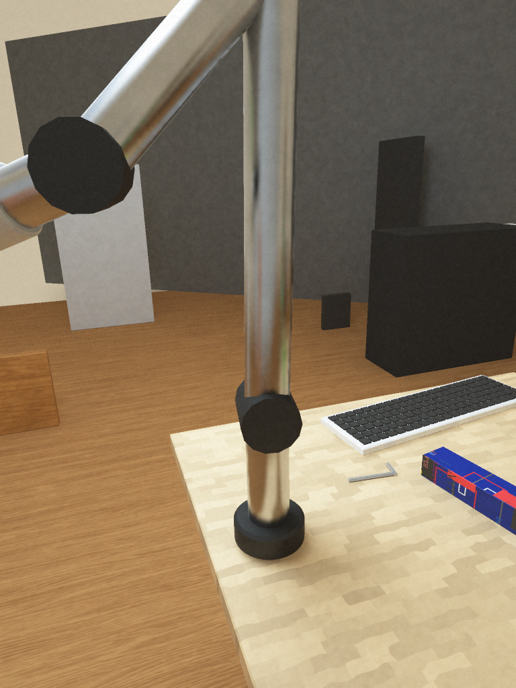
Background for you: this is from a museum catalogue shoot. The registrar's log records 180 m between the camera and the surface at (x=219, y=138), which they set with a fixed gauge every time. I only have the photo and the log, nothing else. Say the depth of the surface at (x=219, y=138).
That 180 m doesn't fit this picture. I'd estimate 175.8 inches.

